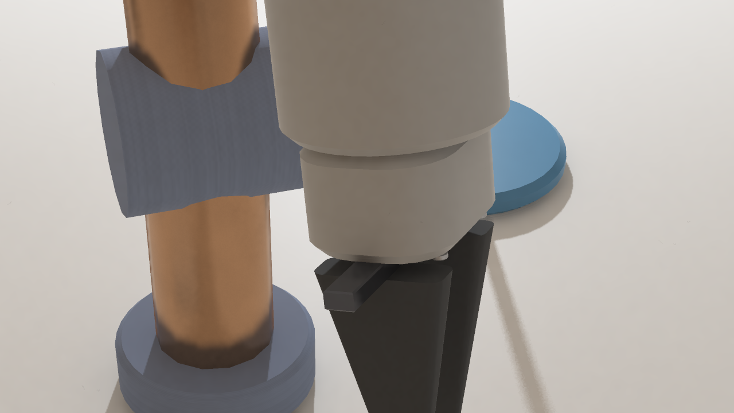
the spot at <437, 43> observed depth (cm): 40.9
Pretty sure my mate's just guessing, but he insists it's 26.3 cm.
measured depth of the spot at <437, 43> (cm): 40.9
